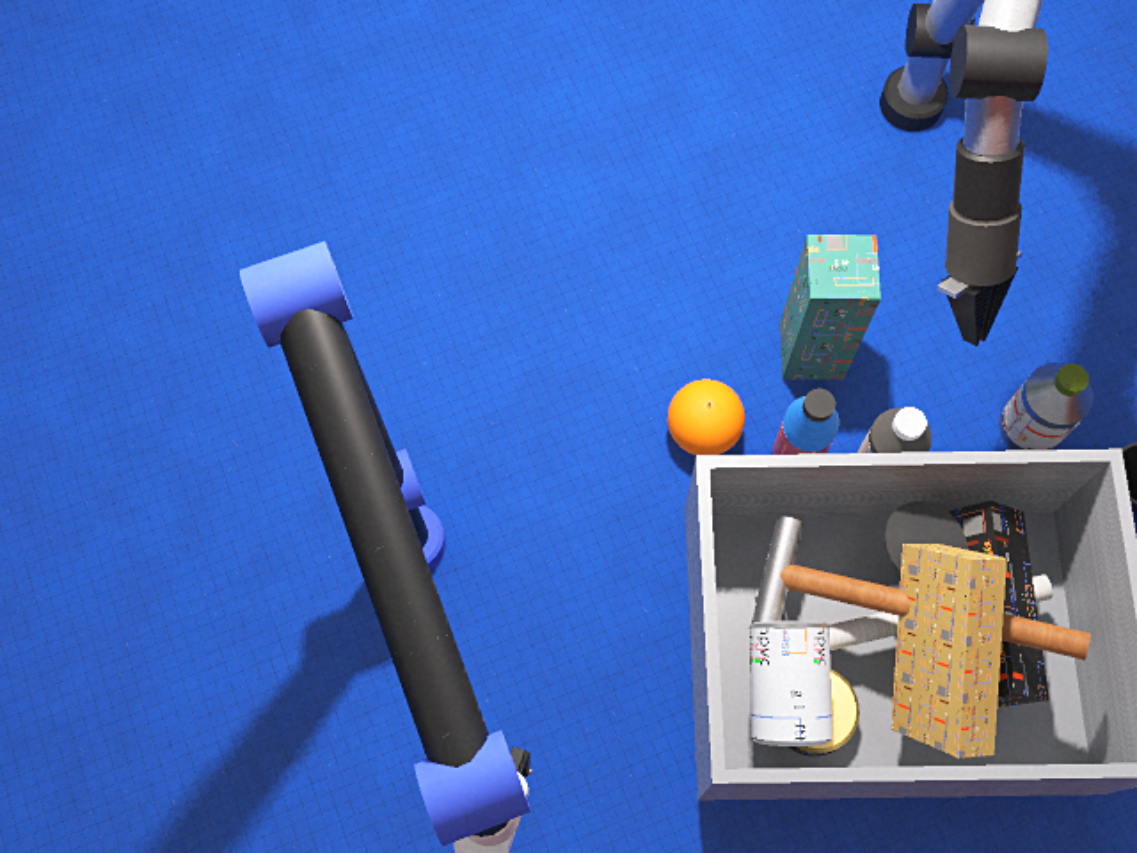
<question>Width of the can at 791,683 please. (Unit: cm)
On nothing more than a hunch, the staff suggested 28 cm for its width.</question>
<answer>I'd say 7.2 cm.</answer>
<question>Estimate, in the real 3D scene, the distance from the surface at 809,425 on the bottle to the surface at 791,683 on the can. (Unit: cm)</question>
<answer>I'd say 25.6 cm.</answer>
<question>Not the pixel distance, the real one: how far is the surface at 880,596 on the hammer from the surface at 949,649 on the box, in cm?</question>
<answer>They're about 8.8 cm apart.</answer>
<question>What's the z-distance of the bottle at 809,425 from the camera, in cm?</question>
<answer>Around 130.1 cm.</answer>
